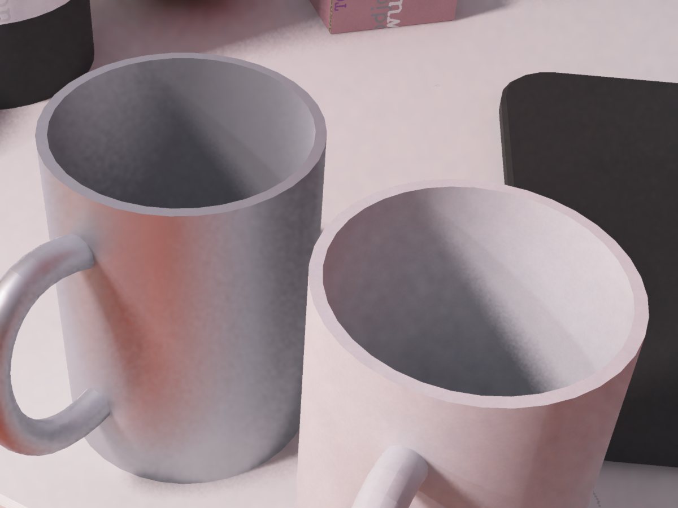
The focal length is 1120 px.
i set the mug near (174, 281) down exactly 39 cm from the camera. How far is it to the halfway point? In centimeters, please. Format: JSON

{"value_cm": 19.5}

